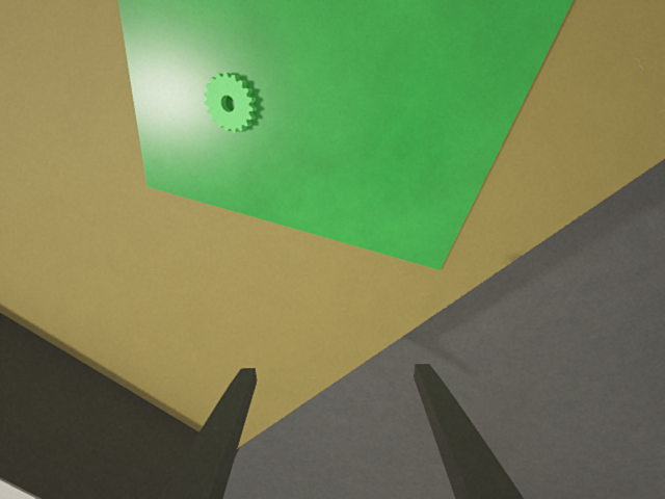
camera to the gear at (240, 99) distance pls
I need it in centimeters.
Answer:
25.5 cm
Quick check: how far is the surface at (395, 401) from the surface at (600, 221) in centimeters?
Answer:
118.4 cm
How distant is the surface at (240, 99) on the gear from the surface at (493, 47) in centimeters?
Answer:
20.9 cm
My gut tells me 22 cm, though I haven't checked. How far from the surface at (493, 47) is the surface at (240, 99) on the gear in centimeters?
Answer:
20.9 cm
